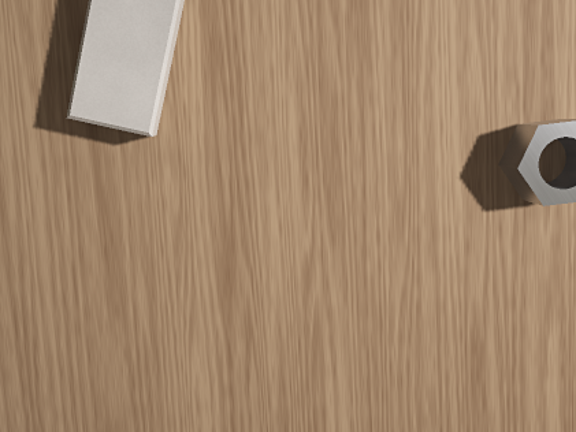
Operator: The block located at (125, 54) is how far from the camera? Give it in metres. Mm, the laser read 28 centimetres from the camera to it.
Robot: That's given as 0.28 metres.
